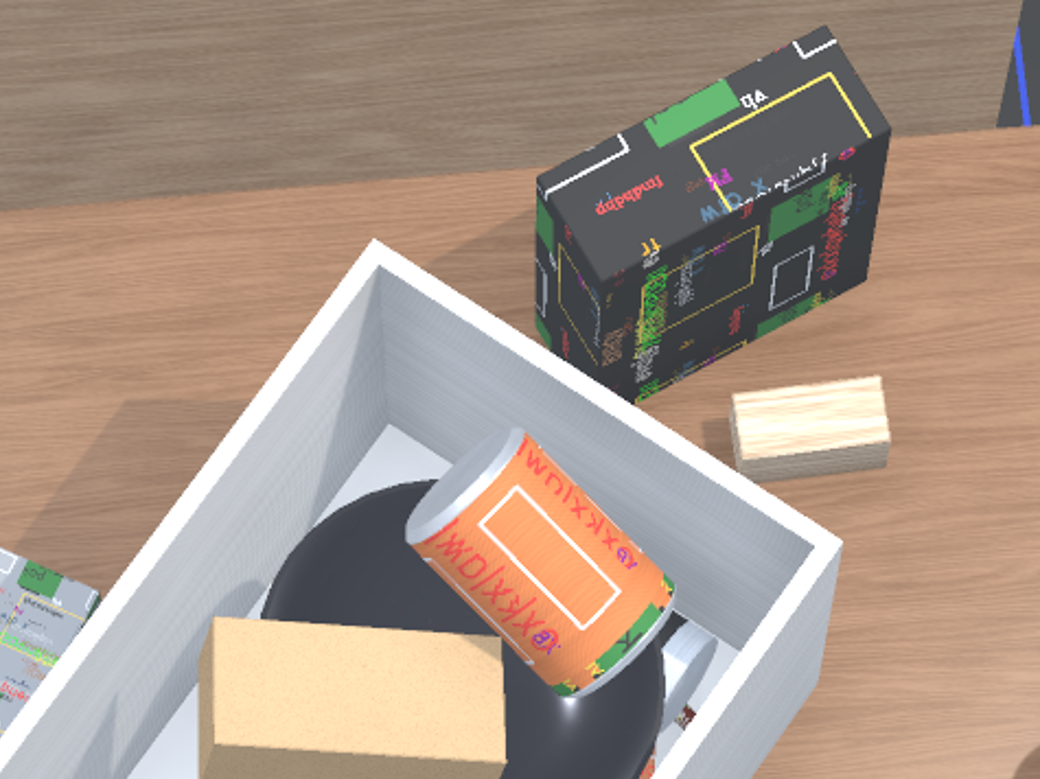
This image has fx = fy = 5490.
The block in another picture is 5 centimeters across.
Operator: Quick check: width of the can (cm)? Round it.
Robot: Something like 7 centimeters.
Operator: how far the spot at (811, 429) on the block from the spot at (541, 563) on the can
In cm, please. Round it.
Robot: approx 27 centimeters
